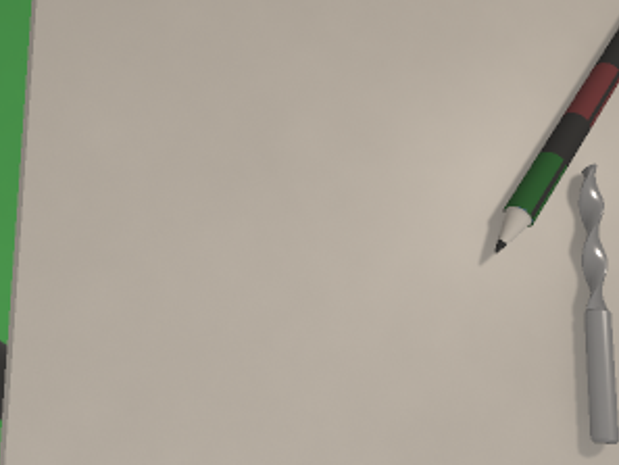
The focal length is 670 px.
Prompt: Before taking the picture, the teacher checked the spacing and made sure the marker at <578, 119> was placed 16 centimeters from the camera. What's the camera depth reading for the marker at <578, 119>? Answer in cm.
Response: 16 centimeters.

